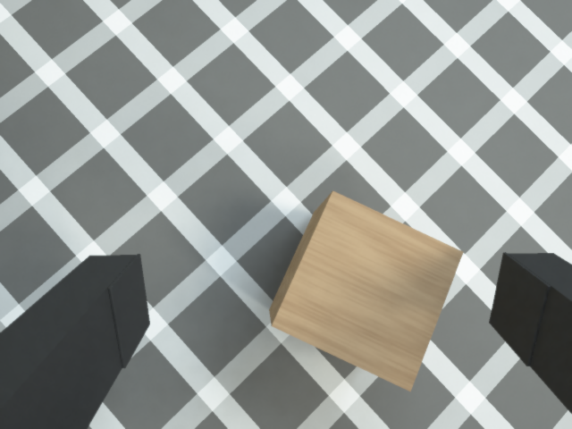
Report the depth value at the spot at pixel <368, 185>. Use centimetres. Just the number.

16.4

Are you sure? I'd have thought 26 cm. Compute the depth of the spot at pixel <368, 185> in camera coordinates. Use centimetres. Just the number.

16.4

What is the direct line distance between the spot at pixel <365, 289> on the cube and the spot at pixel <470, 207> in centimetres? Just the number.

8.2

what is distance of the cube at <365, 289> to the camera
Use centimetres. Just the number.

11.3

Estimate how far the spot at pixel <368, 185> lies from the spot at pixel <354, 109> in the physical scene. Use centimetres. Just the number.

3.5

